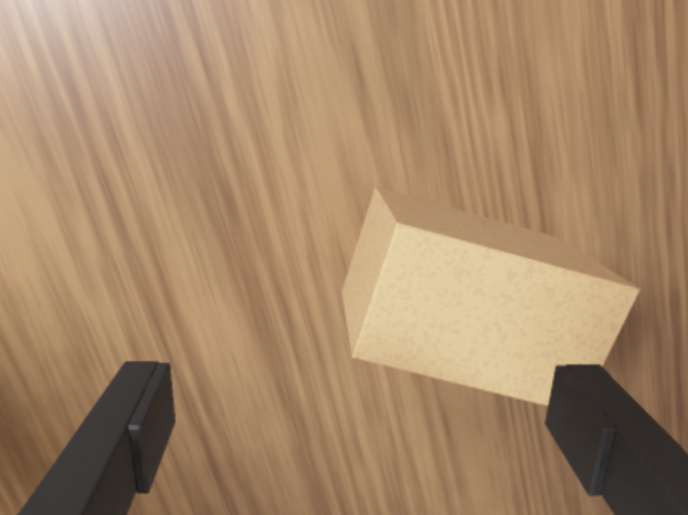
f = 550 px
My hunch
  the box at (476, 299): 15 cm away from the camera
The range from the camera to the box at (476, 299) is 20.3 cm.
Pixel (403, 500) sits 31.5 cm from the camera.
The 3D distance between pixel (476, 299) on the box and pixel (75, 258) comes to 18.7 cm.
